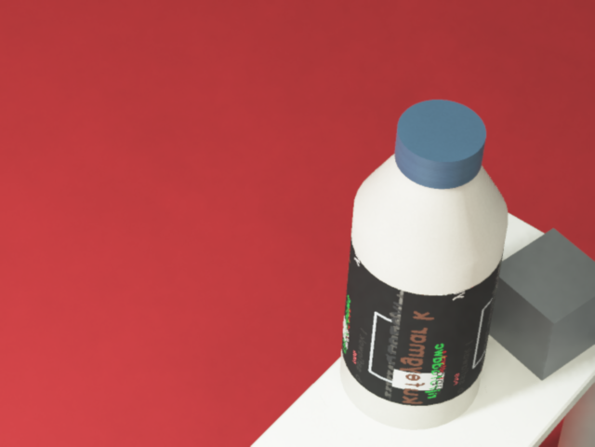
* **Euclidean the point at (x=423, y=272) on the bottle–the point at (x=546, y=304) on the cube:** 8.4 centimetres
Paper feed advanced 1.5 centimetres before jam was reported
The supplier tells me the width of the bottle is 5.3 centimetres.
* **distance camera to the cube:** 70.9 centimetres
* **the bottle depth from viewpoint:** 64.4 centimetres
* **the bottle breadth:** 5.3 centimetres
